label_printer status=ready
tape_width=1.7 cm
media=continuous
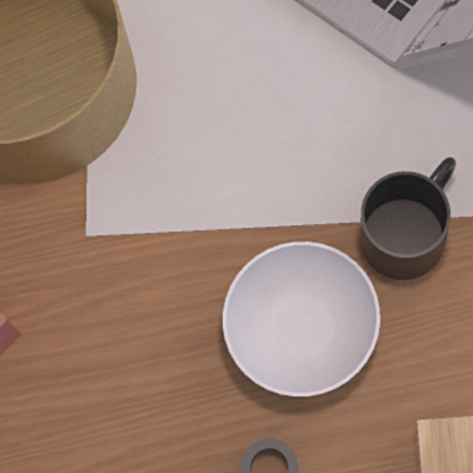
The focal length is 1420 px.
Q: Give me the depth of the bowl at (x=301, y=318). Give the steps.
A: Real size ≈ 13.4 cm
Edges: (223, 318), (379, 318)
Size in pixels = 379 - 223 = 156 px
Depth = focal length * real size / size in pixels = 1420 * 13.4 / 156 = 122.0 cm
